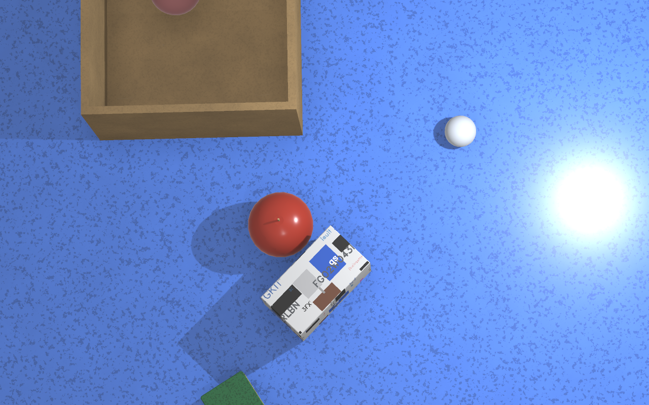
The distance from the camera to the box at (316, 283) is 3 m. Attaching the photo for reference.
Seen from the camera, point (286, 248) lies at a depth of 3 m.
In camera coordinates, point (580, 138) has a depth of 3.1 m.
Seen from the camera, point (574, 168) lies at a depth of 3.1 m.
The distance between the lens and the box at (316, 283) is 3 m.
